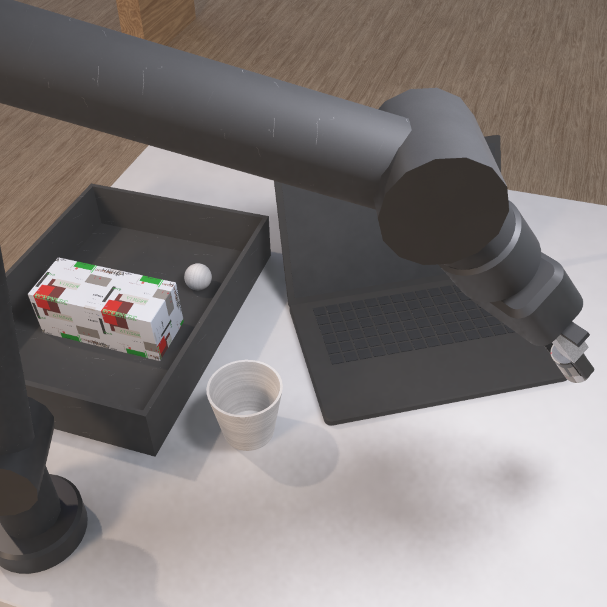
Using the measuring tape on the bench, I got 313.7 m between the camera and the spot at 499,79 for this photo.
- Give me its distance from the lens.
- About 313.7 cm, going by the photo. Is 313.7 m a typo?
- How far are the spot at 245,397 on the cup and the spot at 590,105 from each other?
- 251.6 cm
